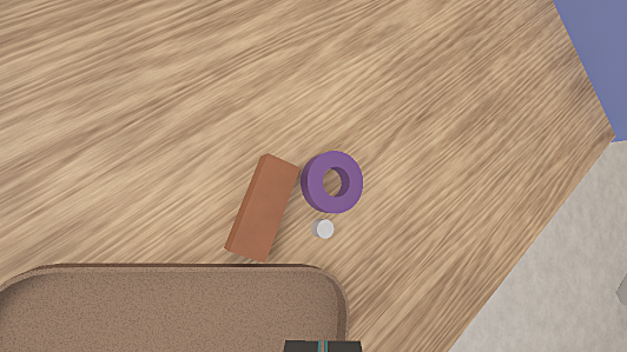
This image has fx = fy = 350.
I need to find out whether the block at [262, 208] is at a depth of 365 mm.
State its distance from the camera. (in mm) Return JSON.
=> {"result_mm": 320}
